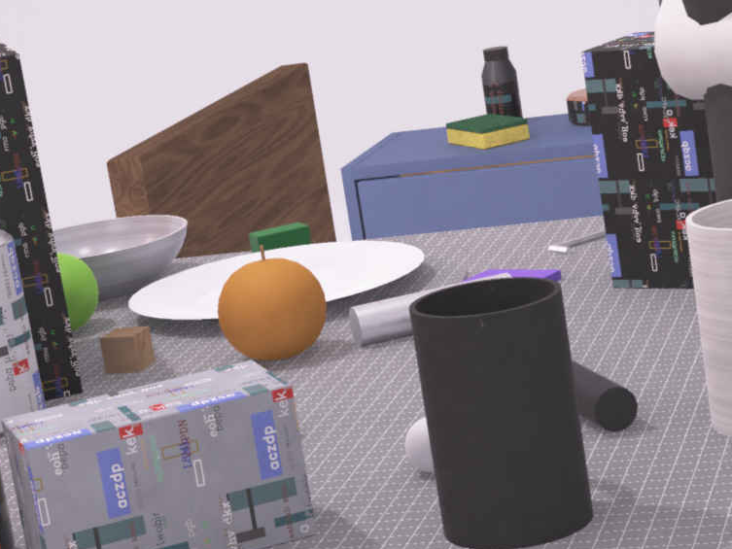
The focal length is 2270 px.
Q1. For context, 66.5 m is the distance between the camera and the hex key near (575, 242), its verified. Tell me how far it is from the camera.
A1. Roughly 66.5 inches. The 66.5 m figure must have the wrong number or unit.

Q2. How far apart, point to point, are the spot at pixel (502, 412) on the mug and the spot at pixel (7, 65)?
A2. ~20.6 inches.

